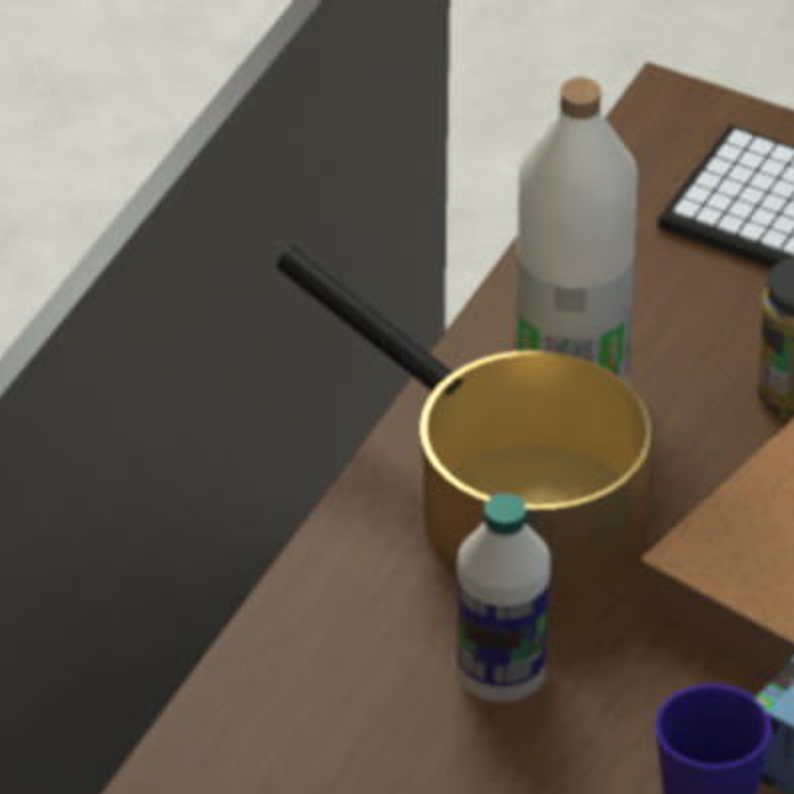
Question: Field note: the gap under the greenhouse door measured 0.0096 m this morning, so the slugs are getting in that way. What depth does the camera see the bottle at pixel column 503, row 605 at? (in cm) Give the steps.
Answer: Actual size ~ 6.5 cm
Endpoints: (457, 595), (547, 597)
Size in pixels = sqrt((547 - 457)**2 + (597 - 595)**2) = 90 px
Focal length ~ 6540 px
Distance = focal length * actual size / size in pixels = 6540 * 6.5 / 90 = 472.3 cm
